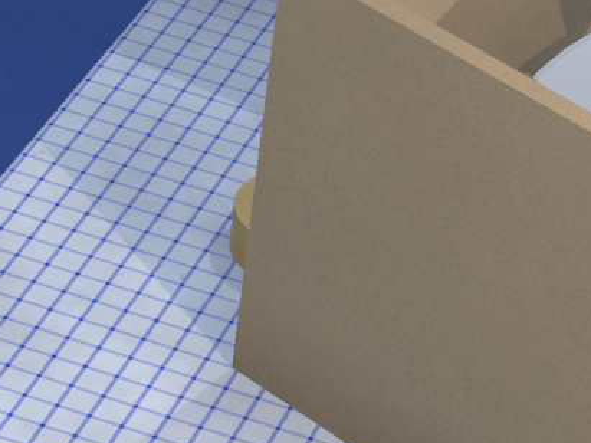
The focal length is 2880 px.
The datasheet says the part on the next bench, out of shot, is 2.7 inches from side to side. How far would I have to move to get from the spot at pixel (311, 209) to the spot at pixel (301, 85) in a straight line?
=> Approximately 1.8 inches.
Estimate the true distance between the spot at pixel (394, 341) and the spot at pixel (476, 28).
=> Approximately 5.2 inches.
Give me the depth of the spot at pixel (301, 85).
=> Approximately 37.5 inches.
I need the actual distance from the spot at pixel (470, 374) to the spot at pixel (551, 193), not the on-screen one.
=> Approximately 3.3 inches.
